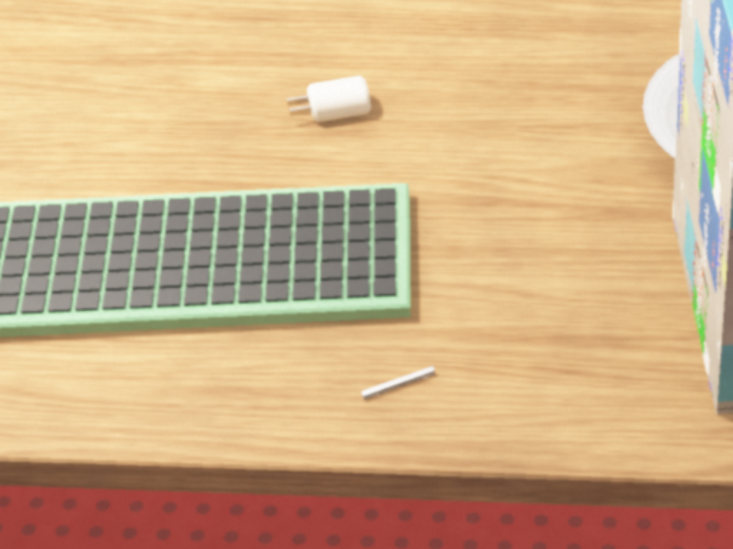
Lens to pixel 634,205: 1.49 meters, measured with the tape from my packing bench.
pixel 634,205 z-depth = 1.49 meters
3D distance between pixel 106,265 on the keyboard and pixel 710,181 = 0.45 meters
